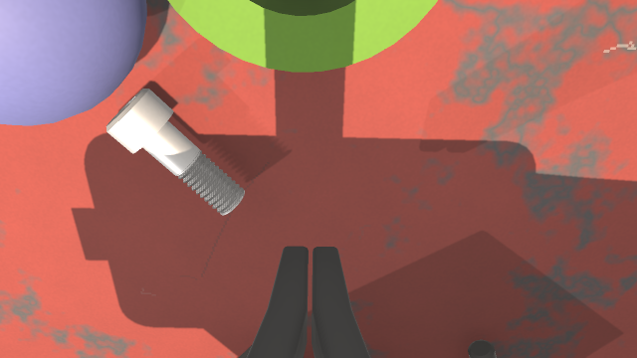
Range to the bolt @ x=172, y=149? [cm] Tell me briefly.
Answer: 10.6 centimetres, roughly.
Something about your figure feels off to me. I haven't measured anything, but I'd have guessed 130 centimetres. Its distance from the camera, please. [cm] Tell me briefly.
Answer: Roughly 10.6 centimetres from the viewpoint.
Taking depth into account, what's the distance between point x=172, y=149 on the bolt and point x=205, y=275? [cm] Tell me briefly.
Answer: About 4.5 centimetres.
